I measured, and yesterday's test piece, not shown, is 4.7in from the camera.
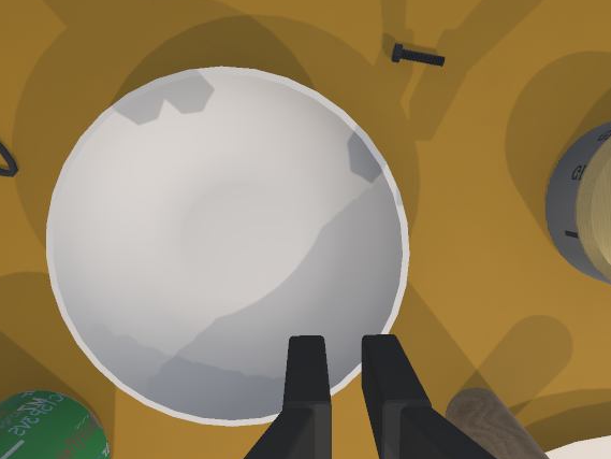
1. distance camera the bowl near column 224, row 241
8.9in.
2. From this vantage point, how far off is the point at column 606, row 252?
Around 7.6in.
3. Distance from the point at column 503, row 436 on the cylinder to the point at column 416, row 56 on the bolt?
Just about 7.2in.
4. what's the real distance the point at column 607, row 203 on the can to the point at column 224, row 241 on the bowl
It comes to 7.1in.
